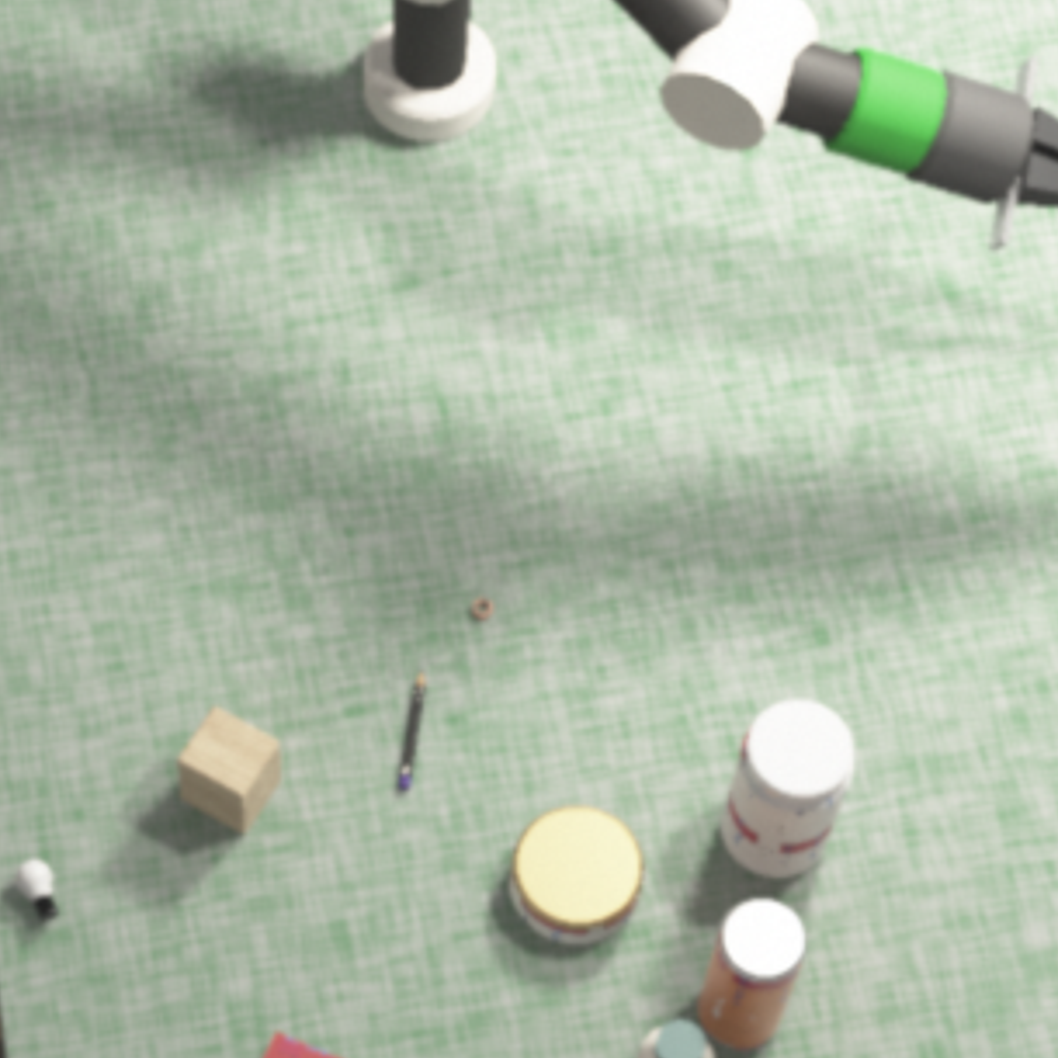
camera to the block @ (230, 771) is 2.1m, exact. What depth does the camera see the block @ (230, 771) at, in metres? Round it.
2.1m
